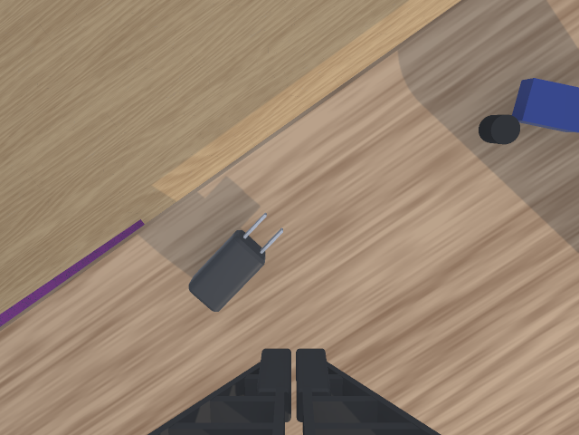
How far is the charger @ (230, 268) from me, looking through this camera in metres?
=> 0.267 m
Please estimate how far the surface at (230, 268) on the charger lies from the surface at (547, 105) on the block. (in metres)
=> 0.191 m
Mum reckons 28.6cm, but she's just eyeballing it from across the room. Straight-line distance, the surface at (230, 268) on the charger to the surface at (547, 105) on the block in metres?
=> 0.191 m
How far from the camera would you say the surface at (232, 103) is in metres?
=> 1.009 m
